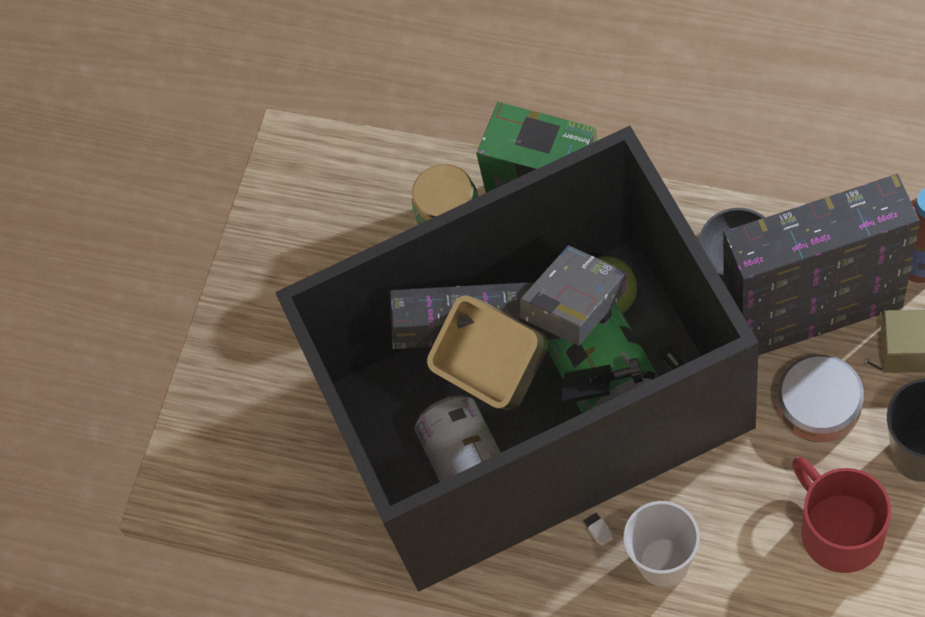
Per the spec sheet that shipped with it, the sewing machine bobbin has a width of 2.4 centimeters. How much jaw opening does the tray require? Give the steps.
Distance from the camera ≈ 183.9 cm
Edges: (441, 328), (533, 378)
Size in pixels = √((533 − 441)² + (378 − 328)²) = 105 px
Focal length ≈ 1940 px
Physical size = distance from the camera × size in pixels / focal length = 183.9 × 105 / 1940 = 10.0 cm
